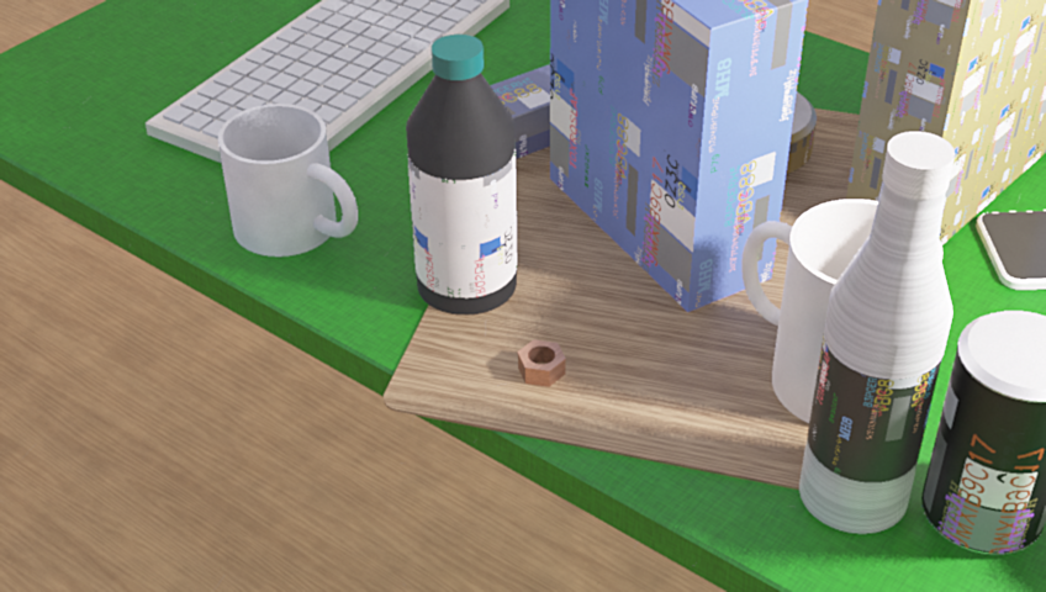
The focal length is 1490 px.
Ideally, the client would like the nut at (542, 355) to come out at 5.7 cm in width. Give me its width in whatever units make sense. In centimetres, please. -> 2.8 cm
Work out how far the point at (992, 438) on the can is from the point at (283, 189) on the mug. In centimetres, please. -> 47.1 cm
